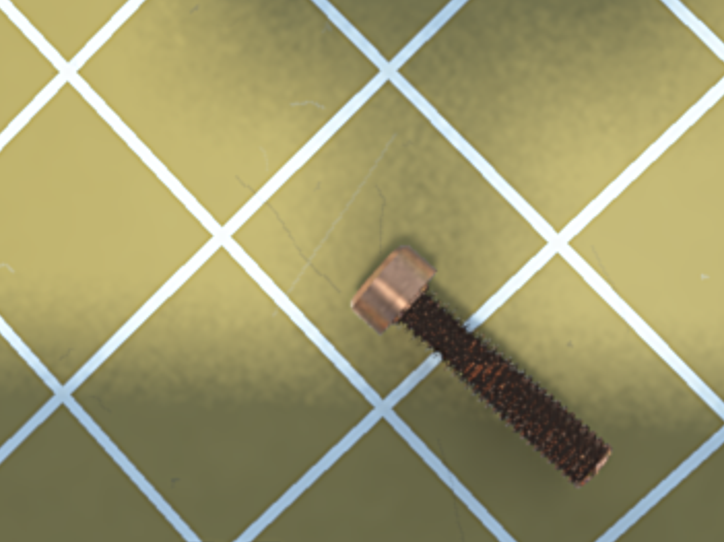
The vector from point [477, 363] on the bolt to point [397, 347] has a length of 15 mm.
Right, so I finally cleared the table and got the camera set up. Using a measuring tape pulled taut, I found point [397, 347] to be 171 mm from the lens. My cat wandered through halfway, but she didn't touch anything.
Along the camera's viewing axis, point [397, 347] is 171 mm out.
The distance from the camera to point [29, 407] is 180 mm.
